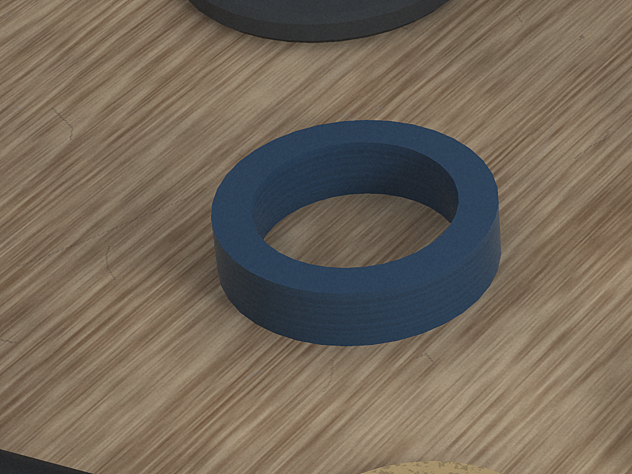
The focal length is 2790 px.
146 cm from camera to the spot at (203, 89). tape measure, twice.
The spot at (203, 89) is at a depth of 146 cm.
